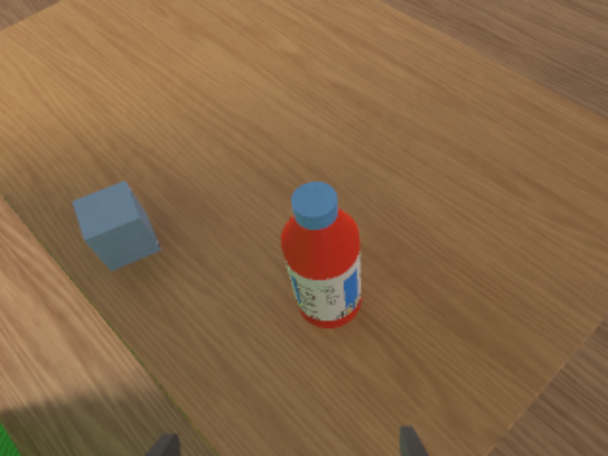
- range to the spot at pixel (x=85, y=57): 689 mm.
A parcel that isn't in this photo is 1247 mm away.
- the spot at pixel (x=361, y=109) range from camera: 572 mm.
